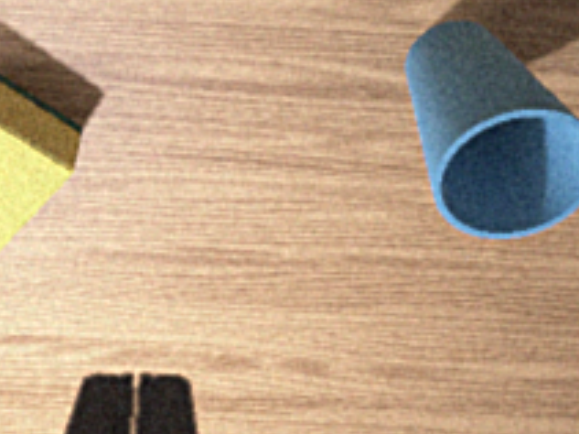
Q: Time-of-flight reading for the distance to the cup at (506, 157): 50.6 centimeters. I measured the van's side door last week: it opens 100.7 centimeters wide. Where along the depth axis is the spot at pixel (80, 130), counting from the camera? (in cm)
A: That's 54 centimeters.
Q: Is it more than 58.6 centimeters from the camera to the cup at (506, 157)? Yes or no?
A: No
